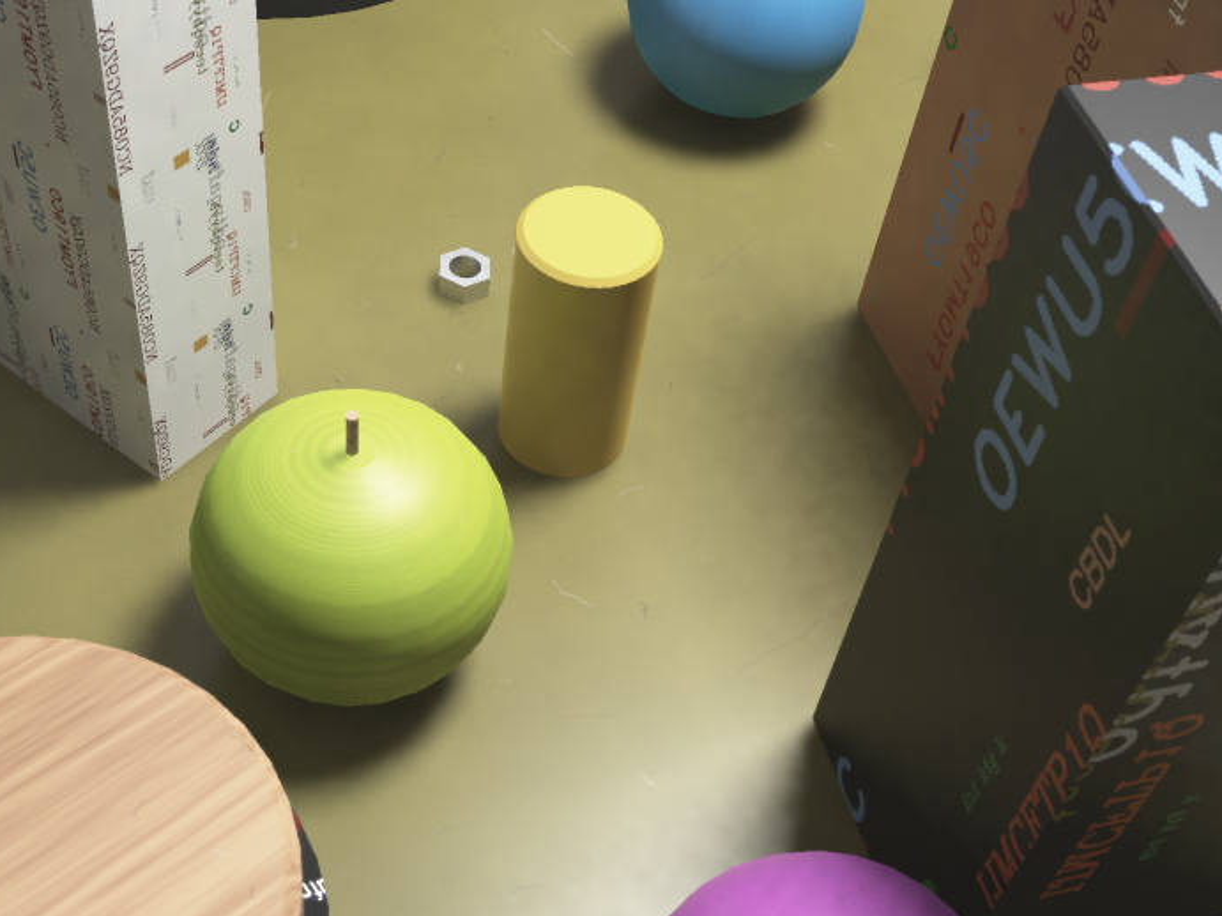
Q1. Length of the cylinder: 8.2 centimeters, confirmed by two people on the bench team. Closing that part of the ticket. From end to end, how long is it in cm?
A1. 8.2 cm

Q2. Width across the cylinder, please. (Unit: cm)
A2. 3.6 cm

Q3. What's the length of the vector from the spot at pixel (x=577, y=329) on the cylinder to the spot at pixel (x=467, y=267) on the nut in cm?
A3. 10.2 cm

